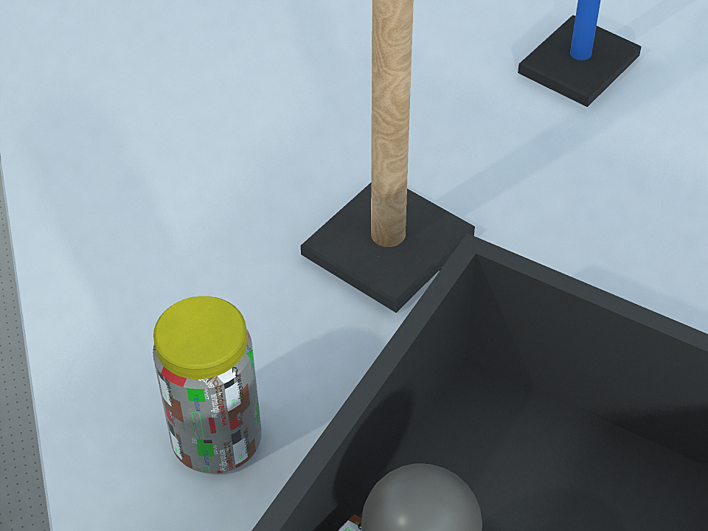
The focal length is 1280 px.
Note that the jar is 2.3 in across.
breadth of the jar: 2.3 in.
